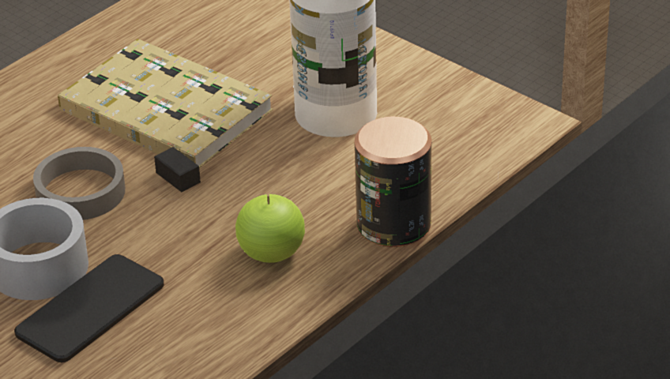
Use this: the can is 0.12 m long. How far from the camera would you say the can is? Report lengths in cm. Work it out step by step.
Actual size = 12.0 cm (as stated)
Edges: (392, 117), (392, 246)
Size in pixels = 246 - 117 = 129 px
Focal length ≈ 1930 px
Distance = focal length · actual size / size in pixels = 1930 · 12.0 / 129 = 179.5 cm
